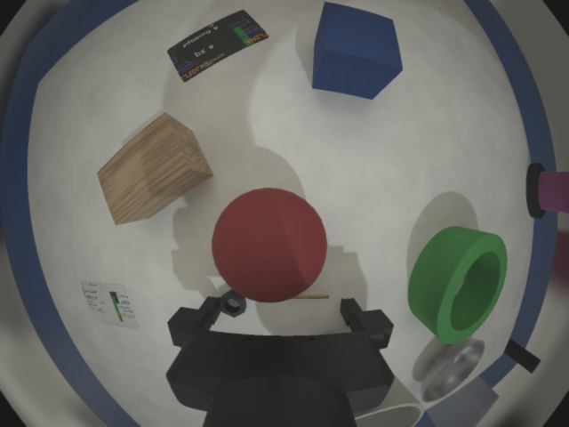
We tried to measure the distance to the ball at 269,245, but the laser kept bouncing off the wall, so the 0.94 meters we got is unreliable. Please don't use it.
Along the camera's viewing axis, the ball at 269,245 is 0.087 meters out.
